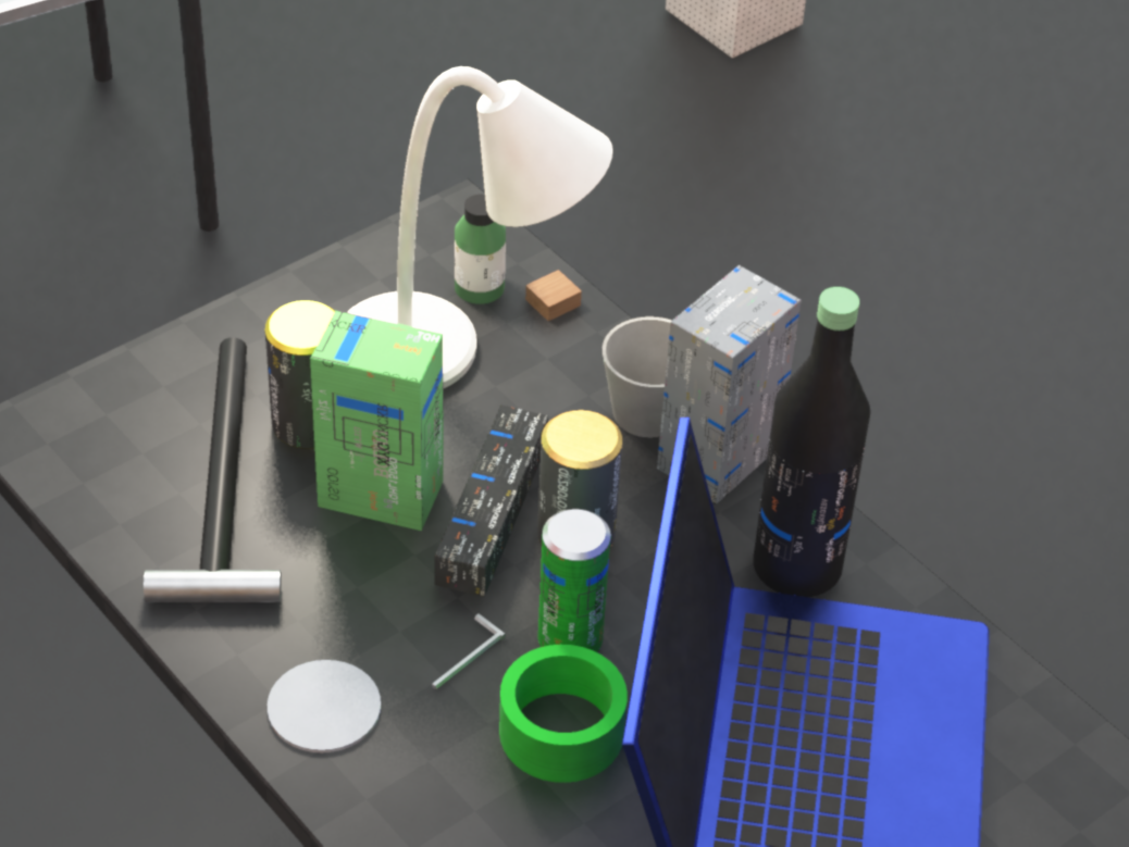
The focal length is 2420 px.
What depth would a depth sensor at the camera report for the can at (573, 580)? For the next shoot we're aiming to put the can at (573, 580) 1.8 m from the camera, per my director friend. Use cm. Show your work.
Real span ≈ 5.2 cm
Edges: (540, 577), (606, 582)
Span in pixels = √((606 − 540)² + (582 − 577)²) = 66 px
Depth = focal length × real span ÷ span in pixels = 2420 × 5.2 ÷ 66 = 190.7 cm
